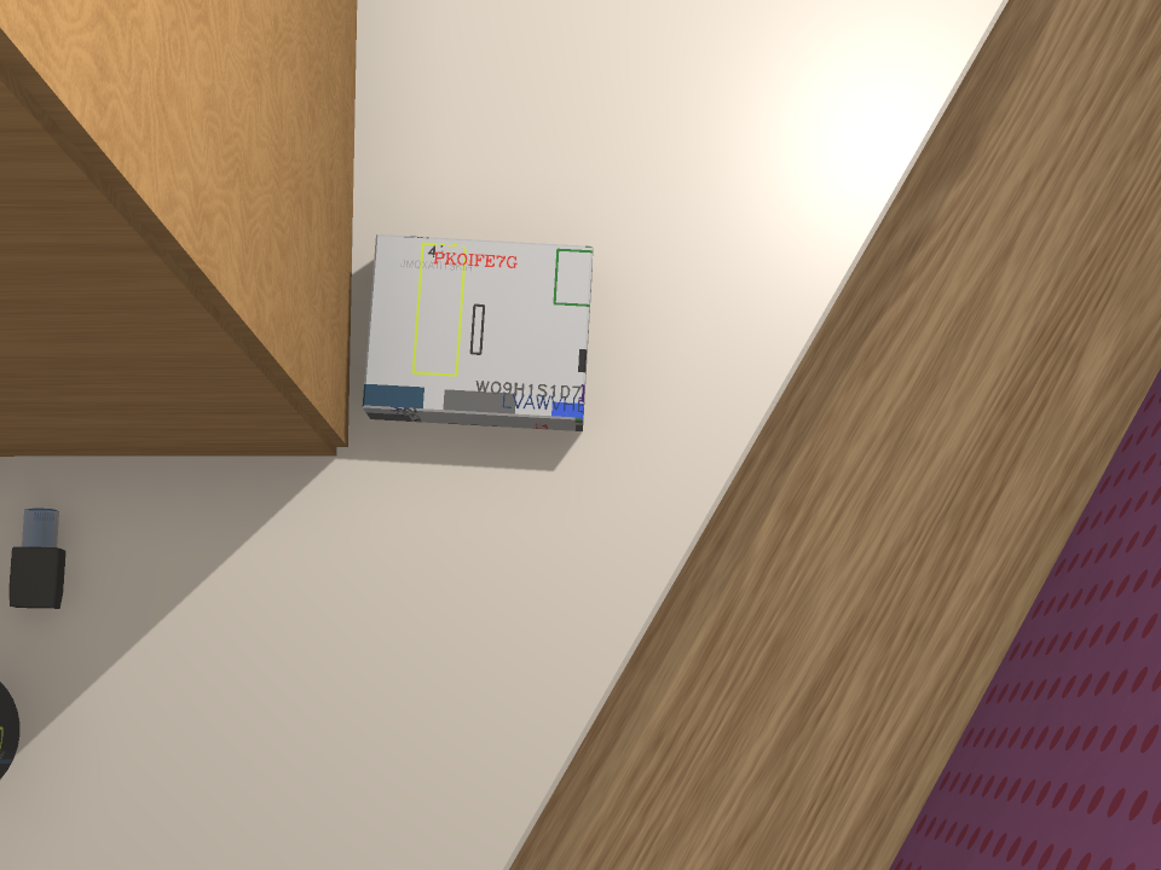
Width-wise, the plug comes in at 20 millimetres.
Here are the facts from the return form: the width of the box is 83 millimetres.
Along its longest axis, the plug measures 37 millimetres.
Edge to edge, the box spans 83 millimetres.
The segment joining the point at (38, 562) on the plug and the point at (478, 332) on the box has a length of 190 millimetres.
